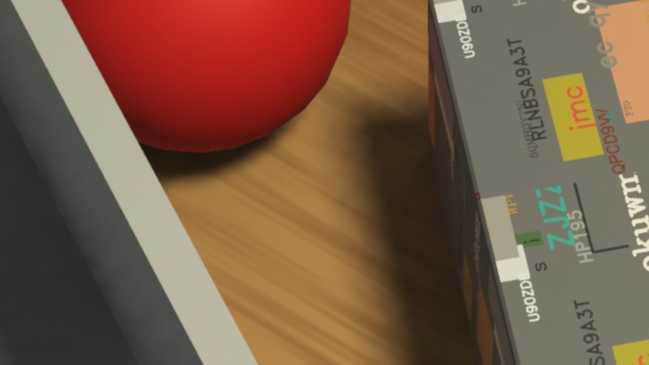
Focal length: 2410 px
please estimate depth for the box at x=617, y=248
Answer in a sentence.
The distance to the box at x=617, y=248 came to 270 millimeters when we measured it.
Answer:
The range from the camera to the box at x=617, y=248 is 270 millimeters.
